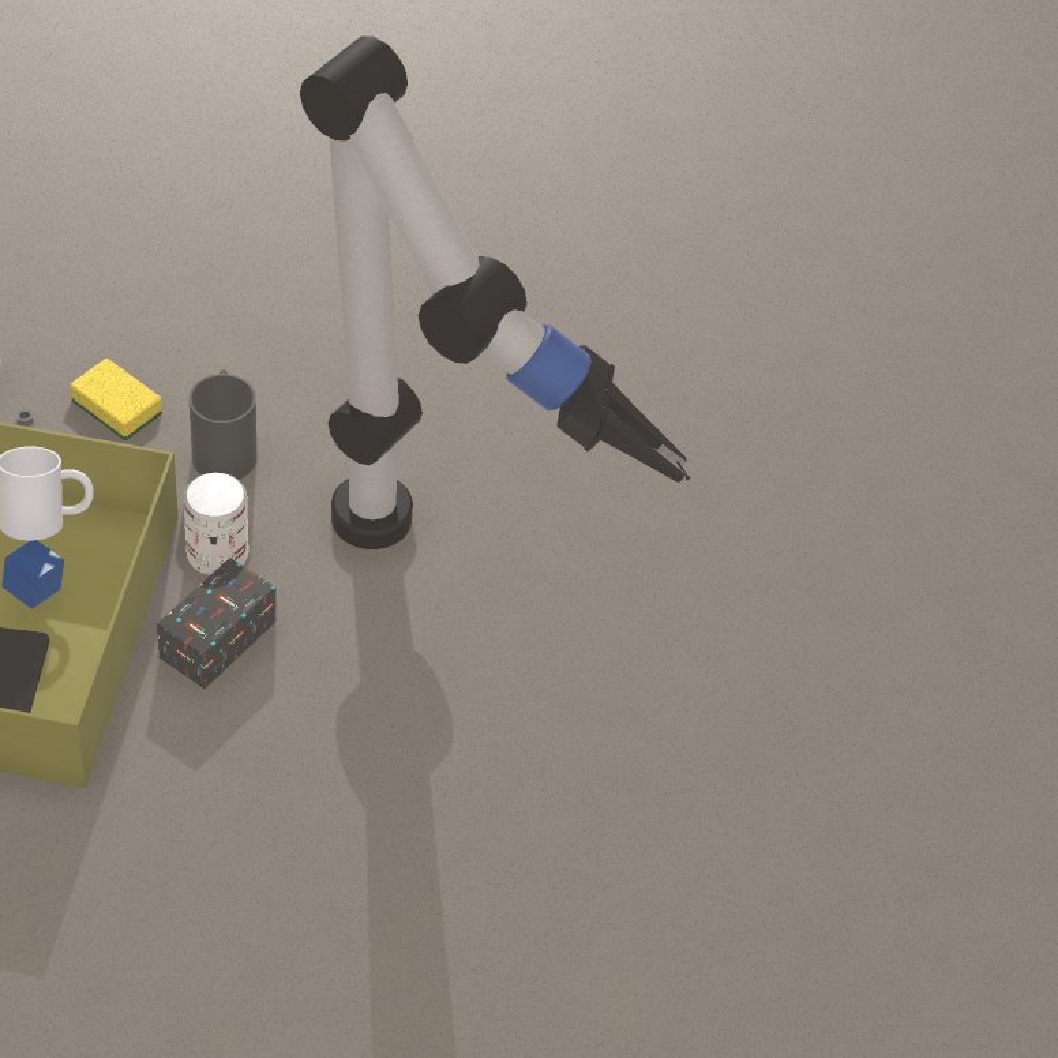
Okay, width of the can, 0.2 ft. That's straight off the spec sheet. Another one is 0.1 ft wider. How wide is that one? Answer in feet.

0.3 ft

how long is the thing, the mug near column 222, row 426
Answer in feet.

0.3 ft

